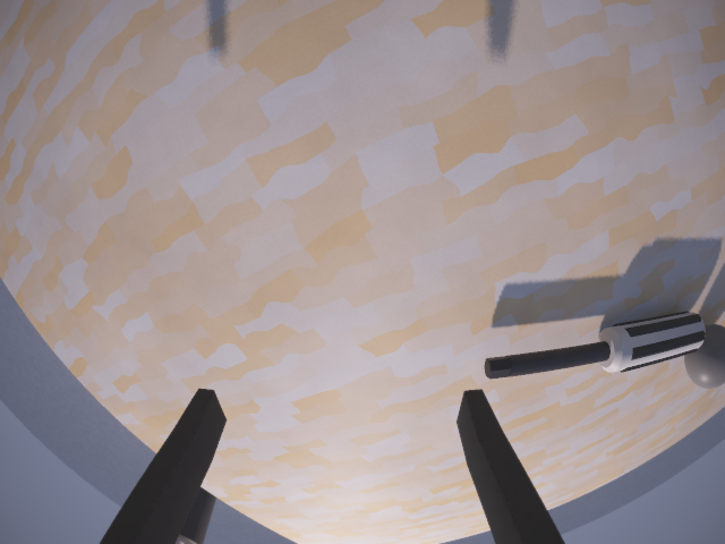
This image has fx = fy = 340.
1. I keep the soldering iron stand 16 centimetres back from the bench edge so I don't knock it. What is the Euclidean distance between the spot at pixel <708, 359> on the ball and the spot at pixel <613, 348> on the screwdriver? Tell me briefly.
About 8.9 centimetres.
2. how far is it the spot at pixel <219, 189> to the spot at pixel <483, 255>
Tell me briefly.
About 10.5 centimetres apart.
